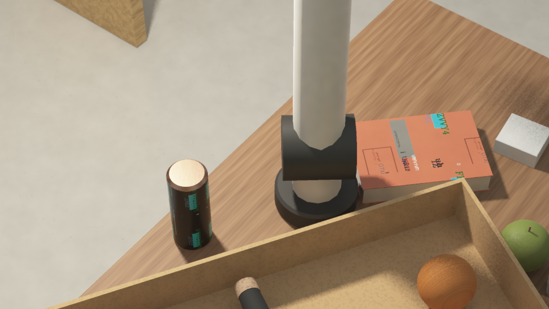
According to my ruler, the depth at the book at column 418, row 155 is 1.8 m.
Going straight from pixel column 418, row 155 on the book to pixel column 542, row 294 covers 0.3 m.
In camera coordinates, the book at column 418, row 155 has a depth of 1.8 m.
